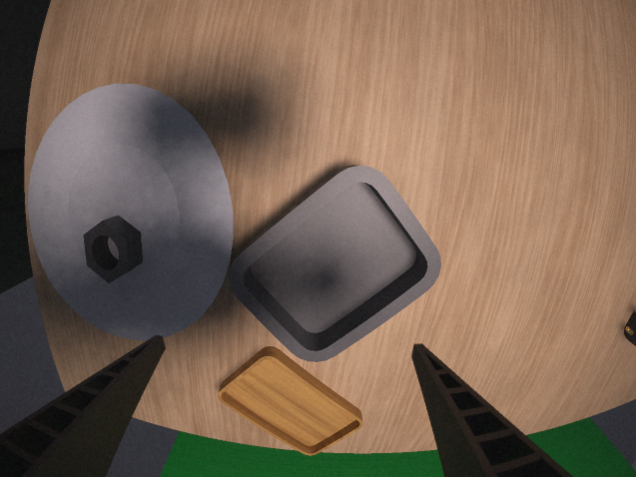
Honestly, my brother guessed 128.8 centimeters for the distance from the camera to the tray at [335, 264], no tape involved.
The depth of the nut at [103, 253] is 15.7 centimeters.
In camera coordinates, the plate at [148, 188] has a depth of 15.6 centimeters.
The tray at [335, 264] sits 16.9 centimeters from the camera.
